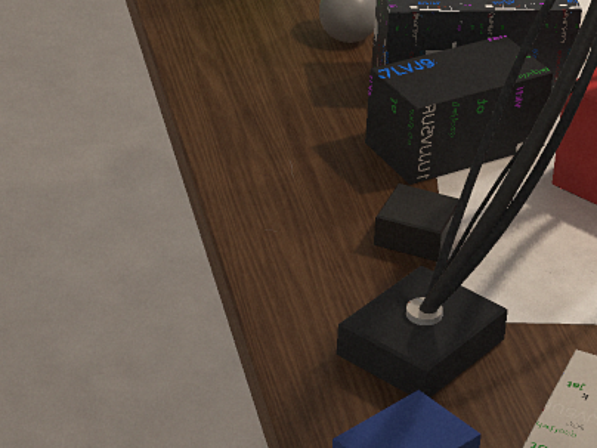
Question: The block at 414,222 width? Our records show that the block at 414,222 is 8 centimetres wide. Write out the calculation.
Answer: Actual size = 8.0 cm (given)
So the width is 8.0 cm.
